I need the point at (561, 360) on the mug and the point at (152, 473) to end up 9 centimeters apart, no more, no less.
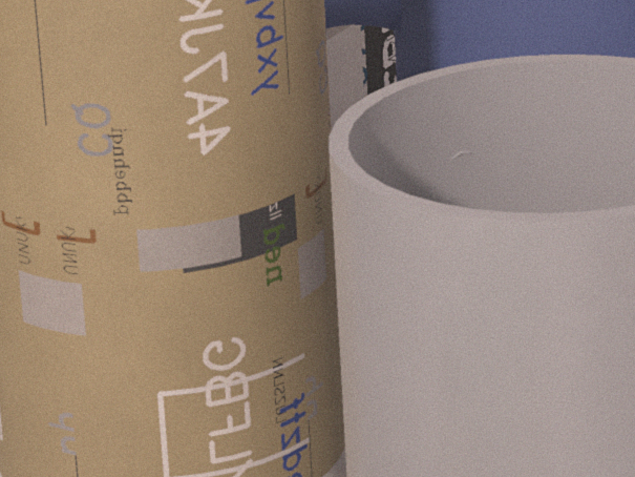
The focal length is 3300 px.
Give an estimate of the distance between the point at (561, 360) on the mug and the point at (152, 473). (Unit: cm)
10.2 centimeters
